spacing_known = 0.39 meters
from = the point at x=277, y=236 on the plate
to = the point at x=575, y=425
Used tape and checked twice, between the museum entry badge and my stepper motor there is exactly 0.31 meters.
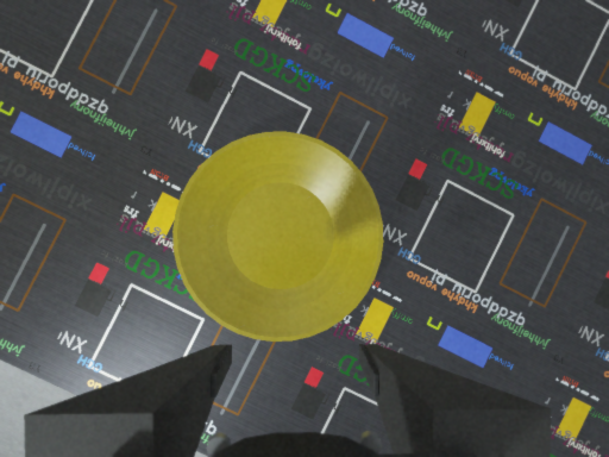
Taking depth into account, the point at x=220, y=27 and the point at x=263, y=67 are 0.06 meters apart.
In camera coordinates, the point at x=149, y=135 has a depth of 0.27 meters.
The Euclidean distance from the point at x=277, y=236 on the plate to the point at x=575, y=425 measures 0.39 meters.
